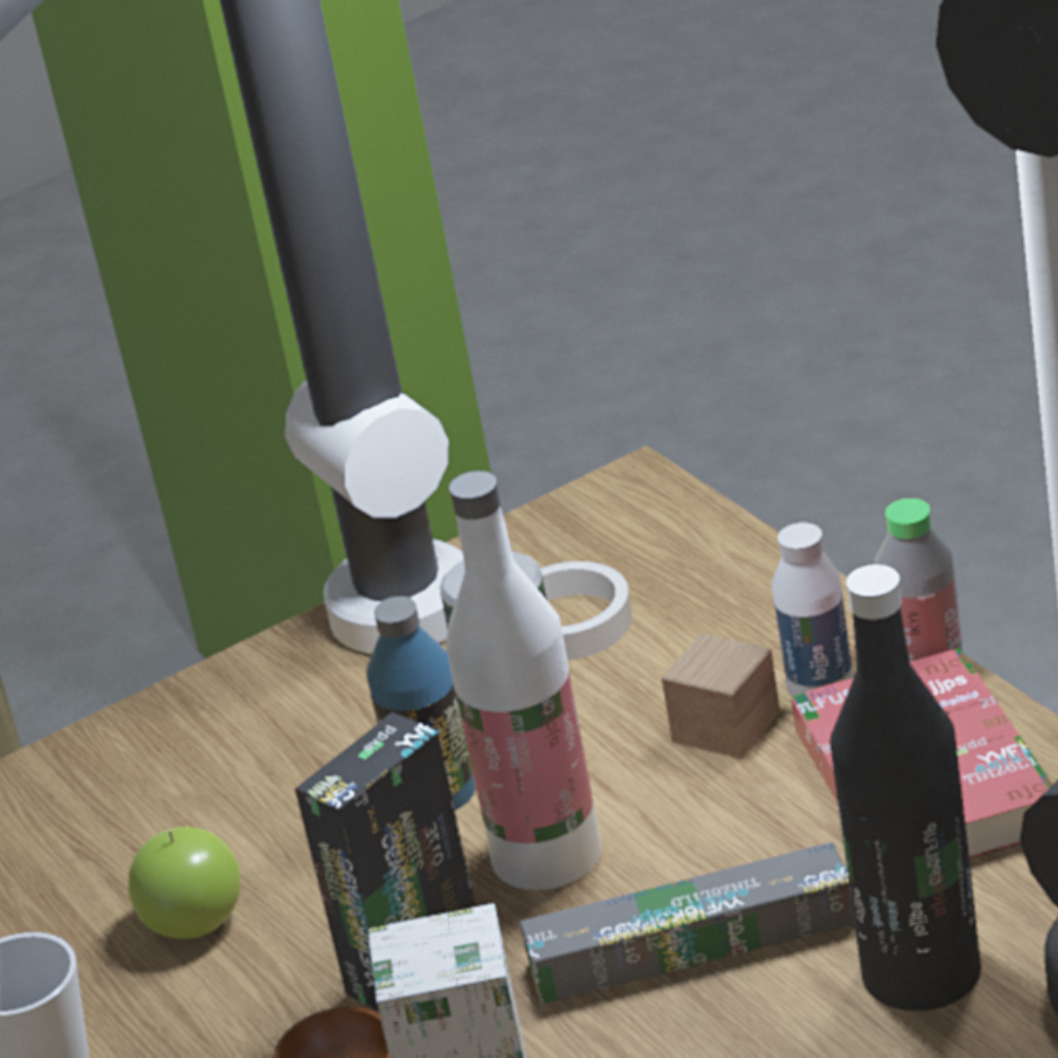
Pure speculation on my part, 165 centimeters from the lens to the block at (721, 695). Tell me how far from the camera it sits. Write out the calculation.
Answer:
Actual size ≈ 8.9 cm
Opposite edges: (661, 681), (779, 708)
Size in the image = √((779 - 661)² + (708 - 681)²) = 121 px
Focal length ≈ 3290 px
Depth = focal length · actual size / size in the image = 3290 · 8.9 / 121 = 242.0 cm
